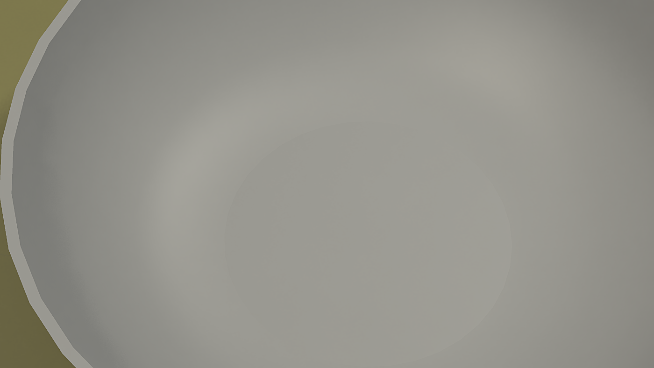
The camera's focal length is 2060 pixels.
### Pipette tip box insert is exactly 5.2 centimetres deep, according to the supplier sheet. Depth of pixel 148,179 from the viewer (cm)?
56.1 centimetres.

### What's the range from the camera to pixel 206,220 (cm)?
56.1 centimetres.

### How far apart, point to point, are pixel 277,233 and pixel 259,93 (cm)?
4.5 centimetres.

